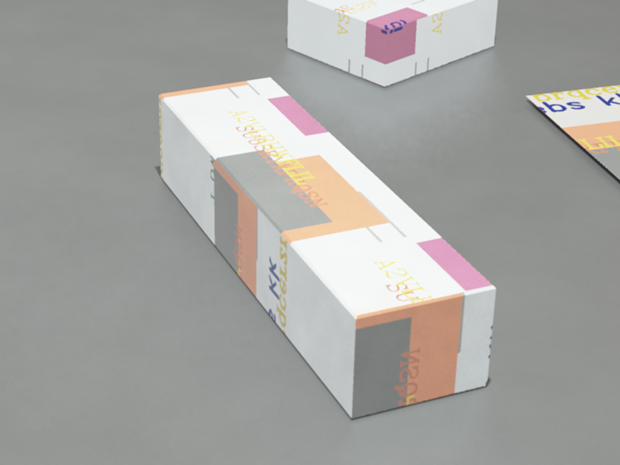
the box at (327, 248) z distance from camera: 470 mm.
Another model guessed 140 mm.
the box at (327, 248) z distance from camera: 470 mm.
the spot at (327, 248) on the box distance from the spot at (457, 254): 41 mm.
